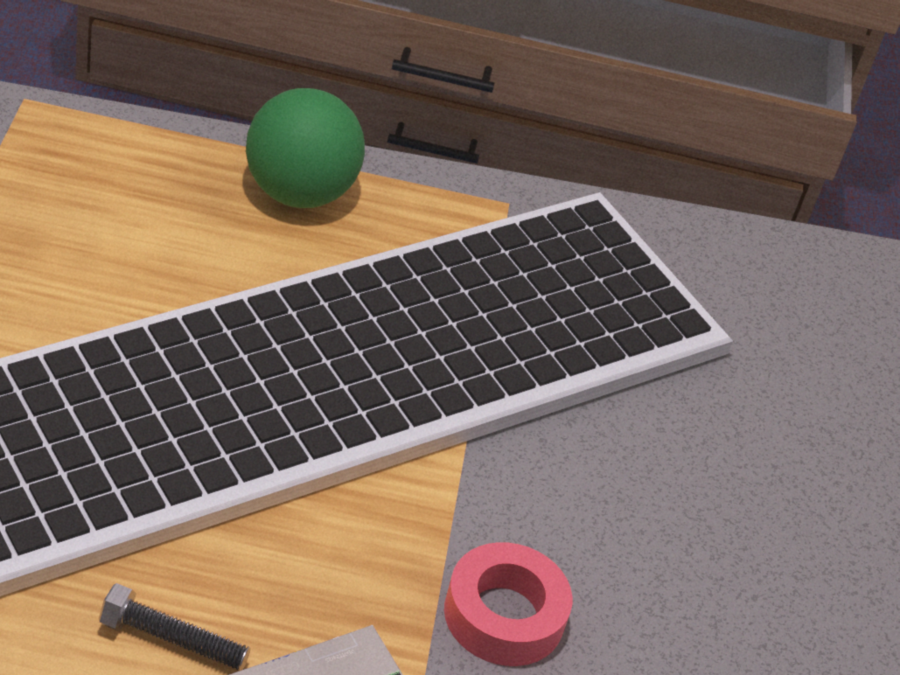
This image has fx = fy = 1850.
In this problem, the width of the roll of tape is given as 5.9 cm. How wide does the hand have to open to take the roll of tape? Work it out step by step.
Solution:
Physical size = 5.9 cm (your figure)
So the width is 5.9 cm.
